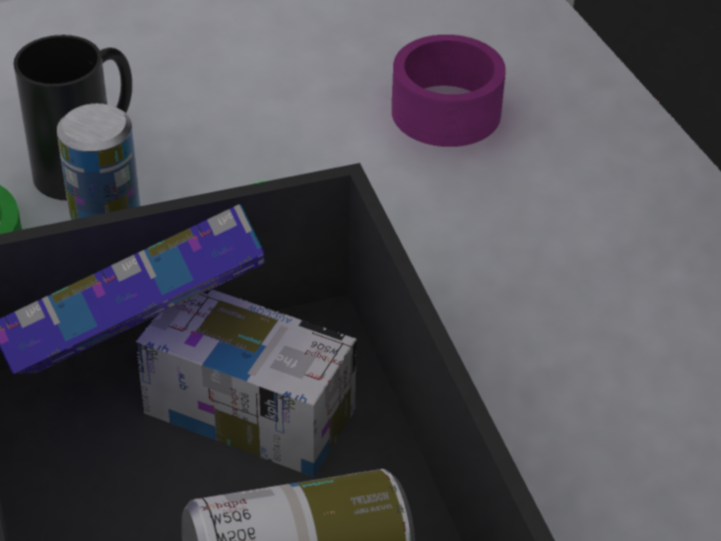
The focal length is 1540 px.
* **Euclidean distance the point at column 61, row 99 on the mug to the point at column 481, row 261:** 0.343 m
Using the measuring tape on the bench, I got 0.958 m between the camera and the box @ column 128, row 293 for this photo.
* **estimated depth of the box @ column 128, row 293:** 0.958 m
